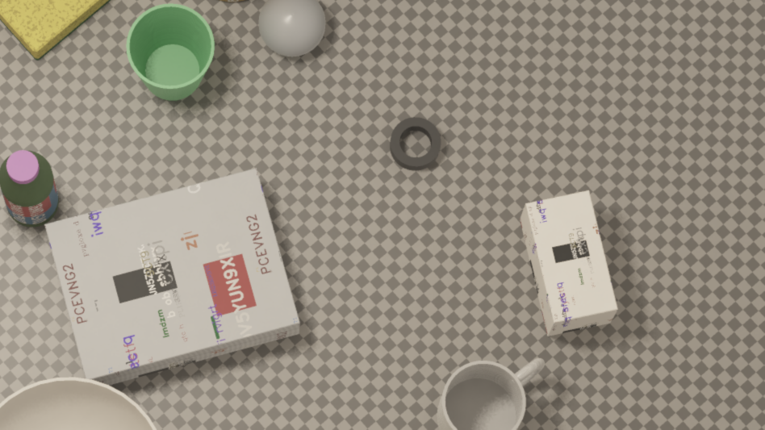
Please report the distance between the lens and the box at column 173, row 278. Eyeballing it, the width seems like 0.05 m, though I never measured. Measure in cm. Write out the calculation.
True span ≈ 21.1 cm
Opposite edges: (67, 307), (278, 250)
Apparent span = sqrt((278 - 67)^2 + (307 - 250)^2) = 219 px
Focal length ≈ 3460 px
Depth = focal length * true span / apparent span = 3460 * 21.1 / 219 = 333.4 cm
